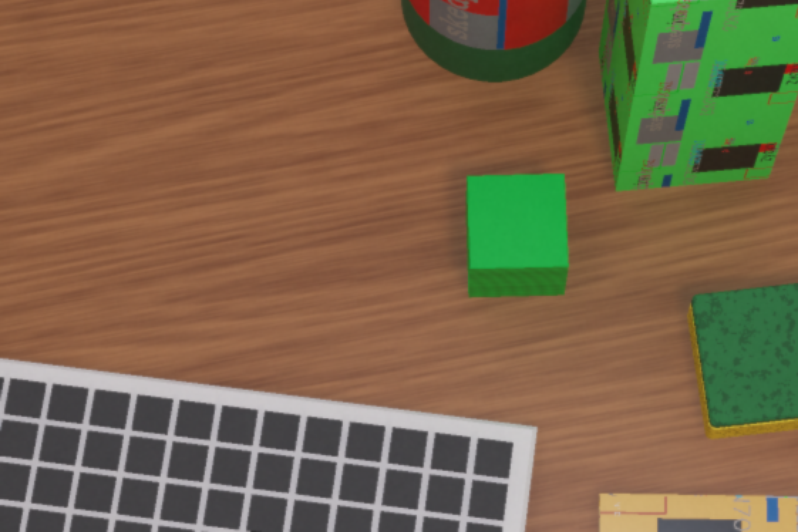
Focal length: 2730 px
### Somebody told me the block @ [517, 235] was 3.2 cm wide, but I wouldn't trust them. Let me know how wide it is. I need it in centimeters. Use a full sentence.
Width-wise, the block @ [517, 235] comes in at 4.4 cm.

